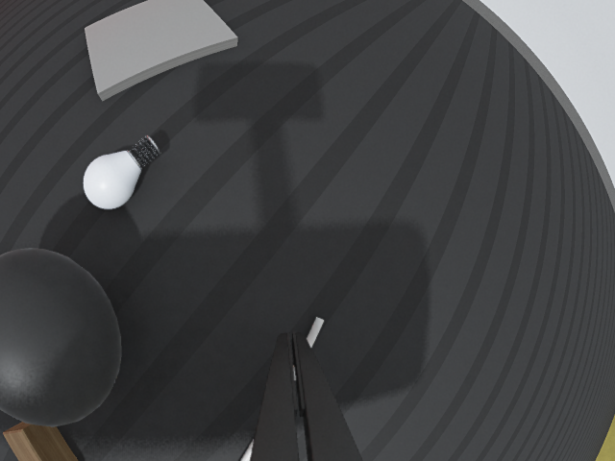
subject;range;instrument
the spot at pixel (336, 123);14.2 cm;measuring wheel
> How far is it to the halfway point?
It works out to 7.1 cm.
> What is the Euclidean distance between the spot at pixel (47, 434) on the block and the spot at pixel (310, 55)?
It comes to 27.1 cm.
